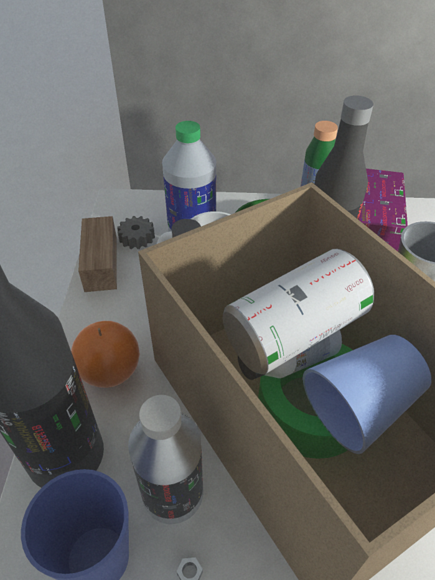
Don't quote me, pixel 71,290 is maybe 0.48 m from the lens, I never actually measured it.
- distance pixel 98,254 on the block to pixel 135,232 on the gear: 0.079 m.
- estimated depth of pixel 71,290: 0.661 m.
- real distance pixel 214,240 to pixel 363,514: 0.292 m.
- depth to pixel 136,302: 0.648 m.
